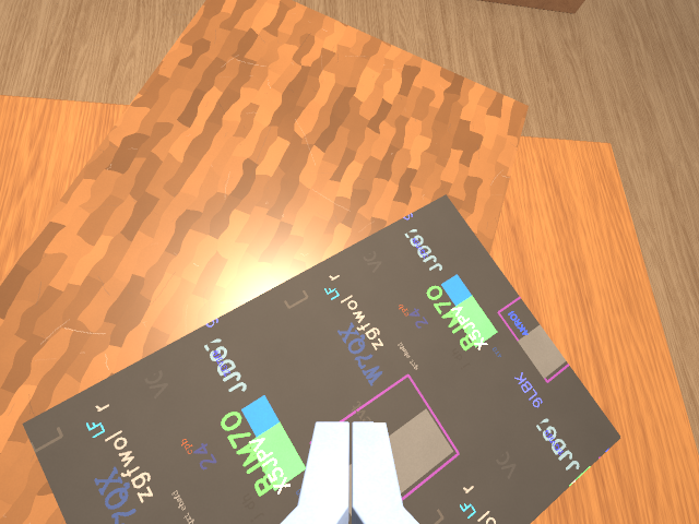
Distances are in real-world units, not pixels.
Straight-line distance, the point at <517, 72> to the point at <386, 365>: 1.387 metres.
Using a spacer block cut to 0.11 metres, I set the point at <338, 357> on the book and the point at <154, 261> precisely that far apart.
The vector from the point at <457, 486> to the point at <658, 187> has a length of 1.375 metres.
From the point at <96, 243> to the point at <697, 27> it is 2.042 metres.
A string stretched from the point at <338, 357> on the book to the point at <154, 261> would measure 0.11 metres.
